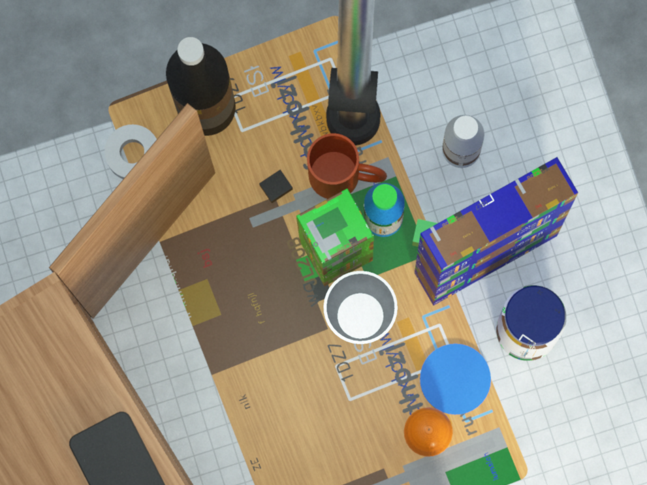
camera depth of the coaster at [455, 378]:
9.8 feet
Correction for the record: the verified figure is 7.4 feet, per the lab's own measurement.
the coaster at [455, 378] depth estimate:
7.4 feet
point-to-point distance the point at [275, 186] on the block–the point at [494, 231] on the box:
1 foot
